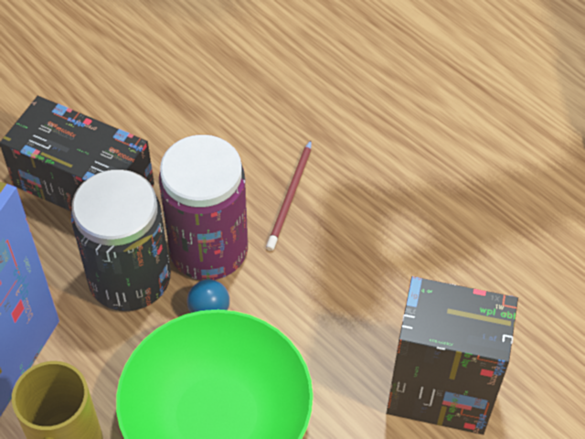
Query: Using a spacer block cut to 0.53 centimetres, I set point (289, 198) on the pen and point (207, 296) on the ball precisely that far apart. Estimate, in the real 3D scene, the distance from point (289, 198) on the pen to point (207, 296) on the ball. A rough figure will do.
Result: I think there's been a mix-up: it looks like 17 centimetres, not 0.53 centimetres.
